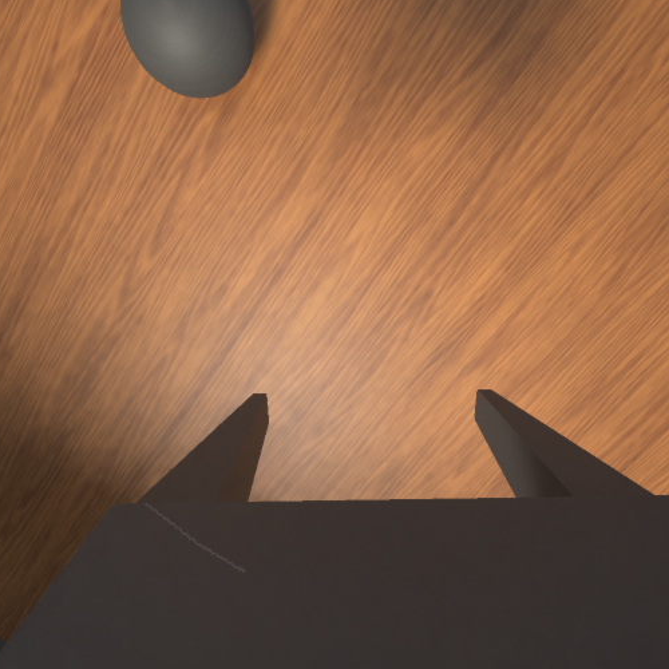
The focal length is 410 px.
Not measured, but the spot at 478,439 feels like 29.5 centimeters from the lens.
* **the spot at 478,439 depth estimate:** 32.7 centimeters
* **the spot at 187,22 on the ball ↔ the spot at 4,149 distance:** 16.6 centimeters
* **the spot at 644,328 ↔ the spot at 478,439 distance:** 14.4 centimeters
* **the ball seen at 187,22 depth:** 18.9 centimeters
